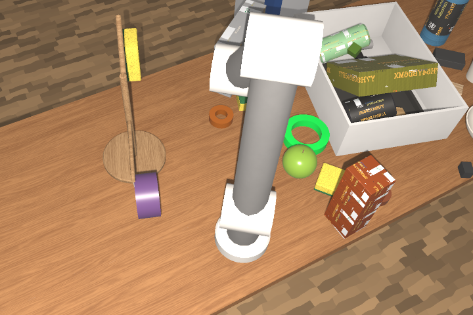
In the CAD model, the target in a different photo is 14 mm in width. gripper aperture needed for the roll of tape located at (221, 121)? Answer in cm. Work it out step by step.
Distance from the camera ≈ 125.7 cm
Edges: (209, 116), (232, 116)
Span in the image = 232 - 209 = 23 px
Focal length ≈ 490 px
Actual span = distance from the camera × span in the image / focal length = 125.7 × 23 / 490 = 5.9 cm
